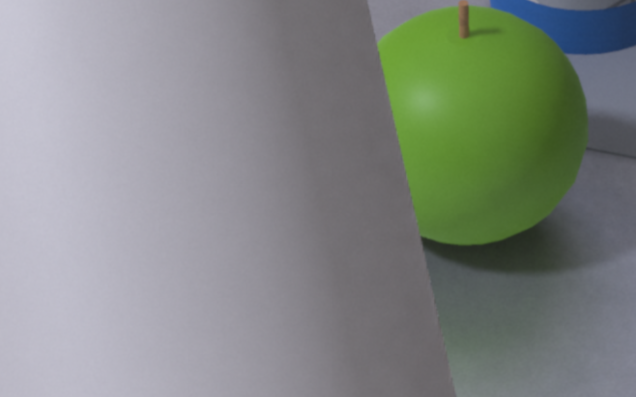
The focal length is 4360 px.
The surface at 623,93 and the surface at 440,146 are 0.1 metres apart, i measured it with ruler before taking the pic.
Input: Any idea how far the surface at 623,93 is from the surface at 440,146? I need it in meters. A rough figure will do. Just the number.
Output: 0.1
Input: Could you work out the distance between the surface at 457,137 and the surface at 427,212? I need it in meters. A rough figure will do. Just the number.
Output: 0.02
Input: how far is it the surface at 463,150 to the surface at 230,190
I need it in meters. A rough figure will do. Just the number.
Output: 0.54
